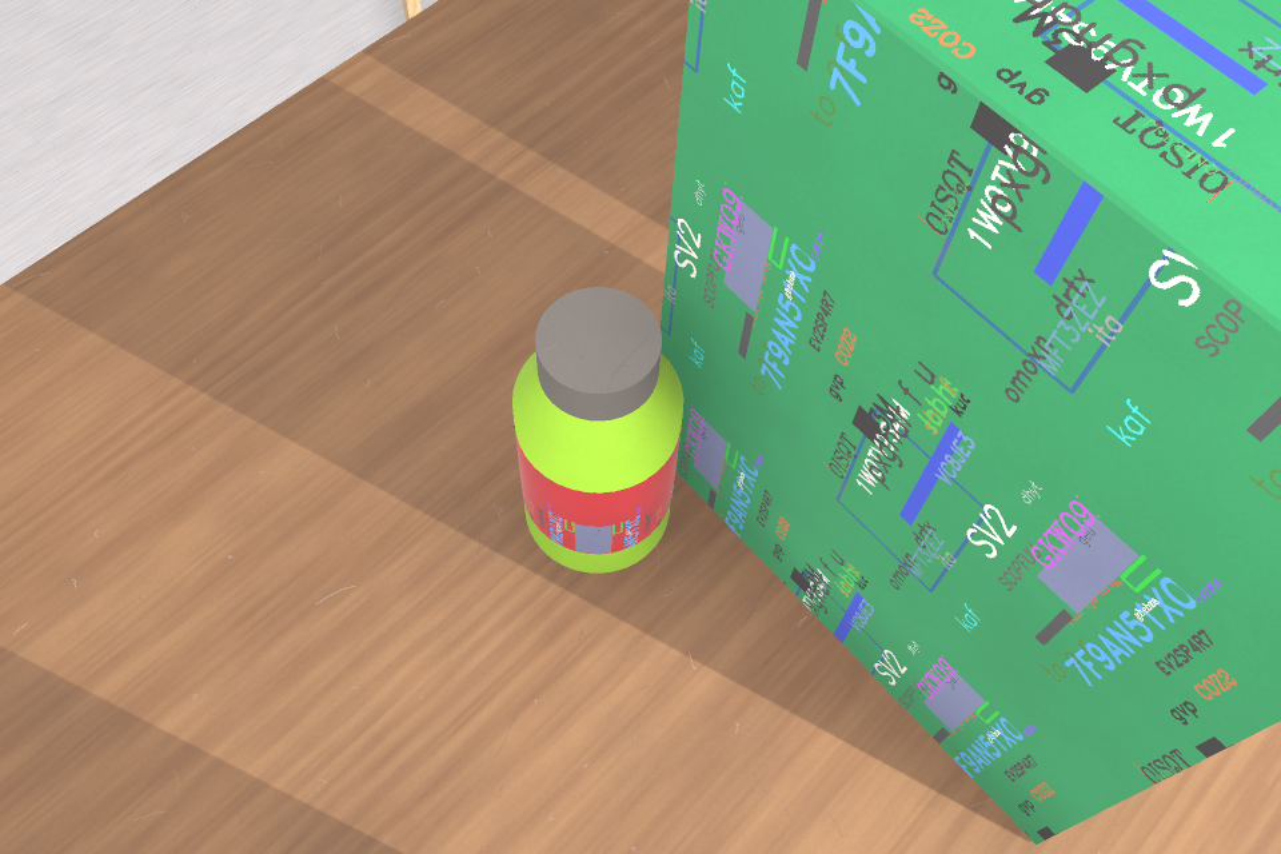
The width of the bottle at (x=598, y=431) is 1.6 inches.
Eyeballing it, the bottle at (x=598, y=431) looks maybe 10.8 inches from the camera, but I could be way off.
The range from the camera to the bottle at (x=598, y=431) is 11.2 inches.
